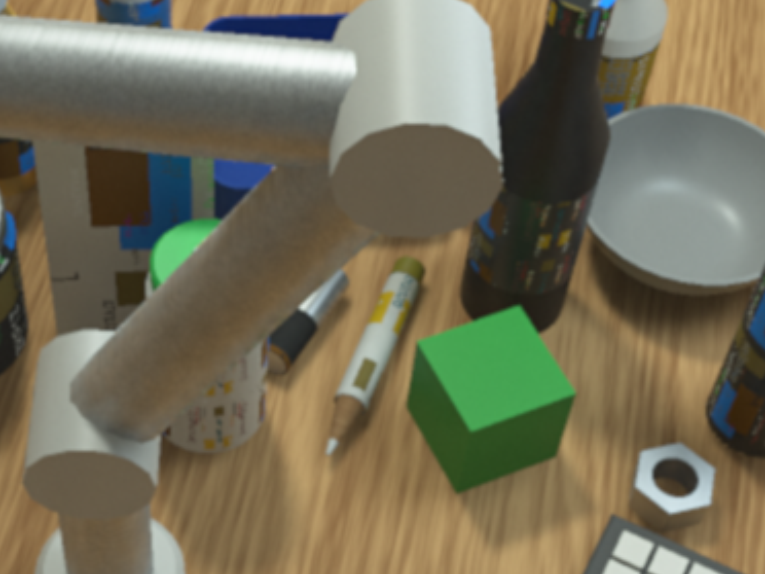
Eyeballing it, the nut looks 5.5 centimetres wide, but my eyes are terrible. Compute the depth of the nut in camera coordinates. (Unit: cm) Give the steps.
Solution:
Actual size ~ 4.1 cm
Edge pixels: (631, 482), (710, 493)
Apparent size = sqrt((710 - 631)**2 + (493 - 482)**2) = 80 px
Focal length ~ 1680 px
Distance from the camera = focal length * actual size / apparent size = 1680 * 4.1 / 80 = 86.1 cm
